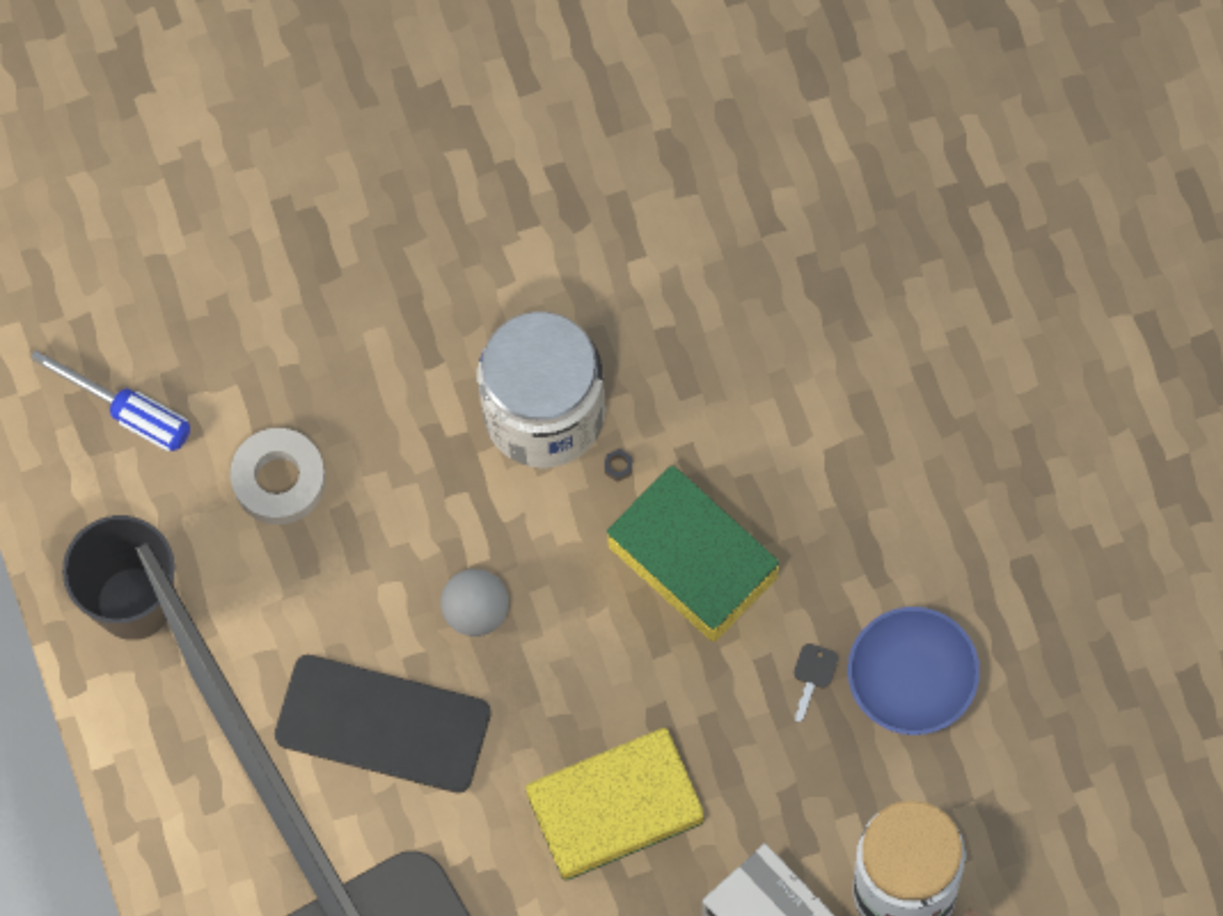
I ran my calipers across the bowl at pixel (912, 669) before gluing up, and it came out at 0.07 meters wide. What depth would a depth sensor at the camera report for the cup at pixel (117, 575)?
approx. 2.65 meters
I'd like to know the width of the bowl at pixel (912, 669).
0.07 meters
